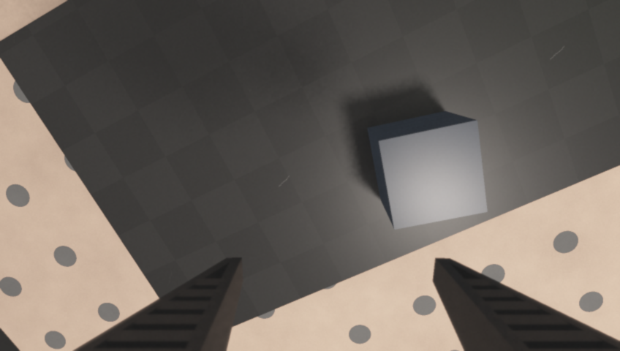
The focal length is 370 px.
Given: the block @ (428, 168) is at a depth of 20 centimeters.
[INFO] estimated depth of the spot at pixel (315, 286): 27.8 centimeters
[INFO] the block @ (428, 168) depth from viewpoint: 20 centimeters
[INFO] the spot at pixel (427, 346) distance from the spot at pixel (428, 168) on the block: 16.7 centimeters
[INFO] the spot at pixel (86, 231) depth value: 27.5 centimeters
